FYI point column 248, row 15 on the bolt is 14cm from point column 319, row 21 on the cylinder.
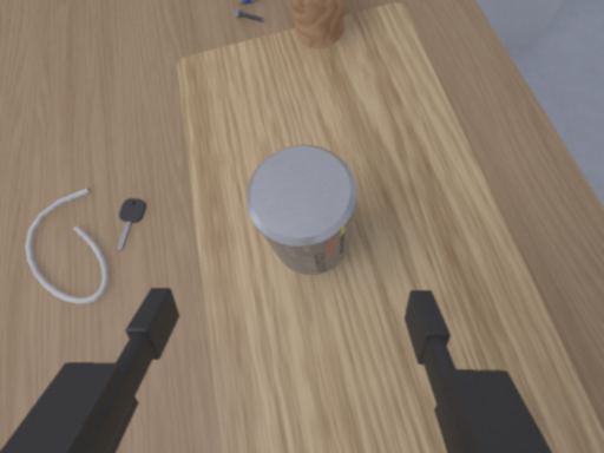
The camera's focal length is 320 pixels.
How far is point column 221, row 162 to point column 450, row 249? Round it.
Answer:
Straight line: 31cm.
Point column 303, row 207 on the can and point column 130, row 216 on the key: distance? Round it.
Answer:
I get 28cm.
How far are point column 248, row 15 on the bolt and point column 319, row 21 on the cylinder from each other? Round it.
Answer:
From what you told me, 14cm.
